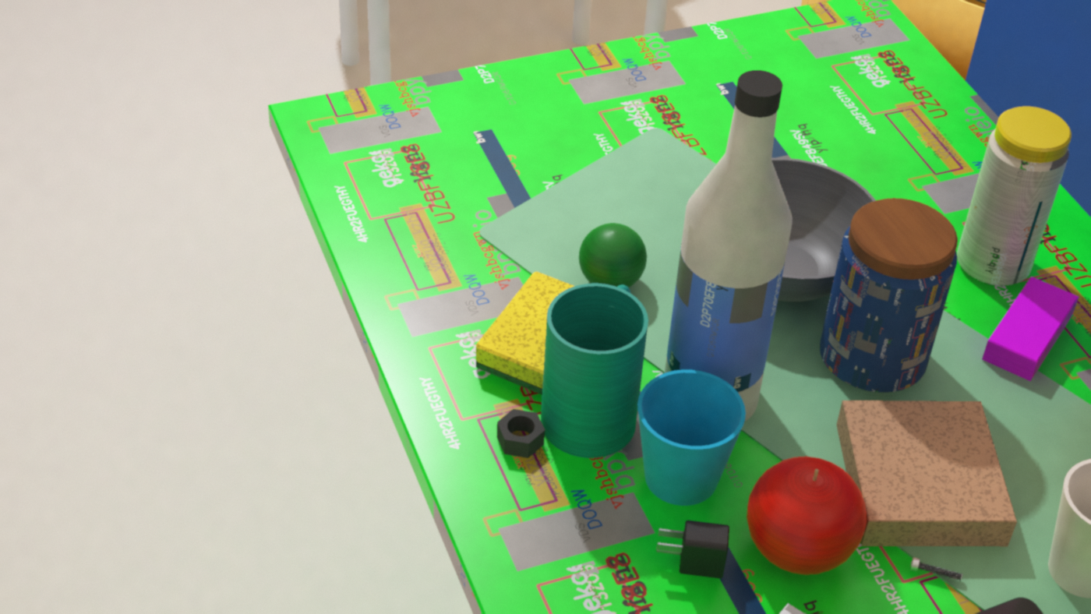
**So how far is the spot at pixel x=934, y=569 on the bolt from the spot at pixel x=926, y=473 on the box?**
Approx. 0.074 m.

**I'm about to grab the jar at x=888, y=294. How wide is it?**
Approx. 0.085 m.

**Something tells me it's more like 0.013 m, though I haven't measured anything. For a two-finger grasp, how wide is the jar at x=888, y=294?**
Approx. 0.085 m.

